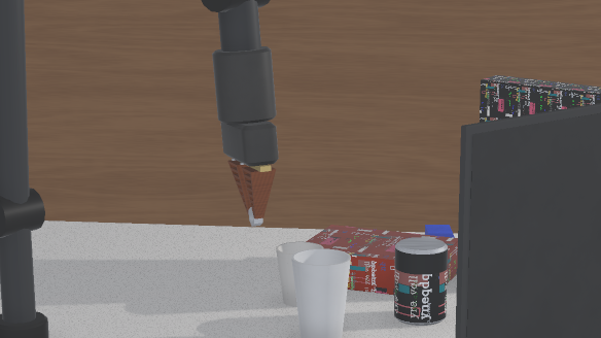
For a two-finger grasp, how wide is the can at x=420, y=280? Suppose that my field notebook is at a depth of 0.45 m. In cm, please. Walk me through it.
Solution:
Depth ≈ 218.6 cm
Edges: (394, 281), (446, 281)
Span in pixels = 446 - 394 = 52 px
Focal length ≈ 1560 px
True span = depth · span in pixels / focal length = 218.6 · 52 / 1560 = 7.3 cm
